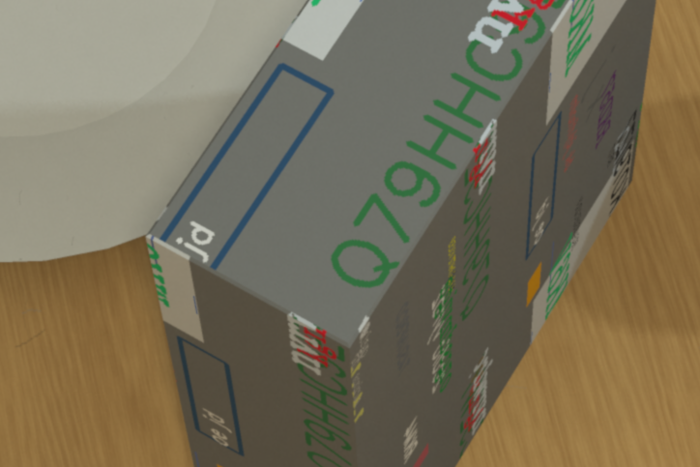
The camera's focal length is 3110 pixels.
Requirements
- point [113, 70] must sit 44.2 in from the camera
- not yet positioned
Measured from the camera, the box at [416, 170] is 30.3 in away.
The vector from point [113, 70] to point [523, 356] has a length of 6.5 in.
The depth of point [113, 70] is 40.1 in.
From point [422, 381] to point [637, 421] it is 5.4 in.
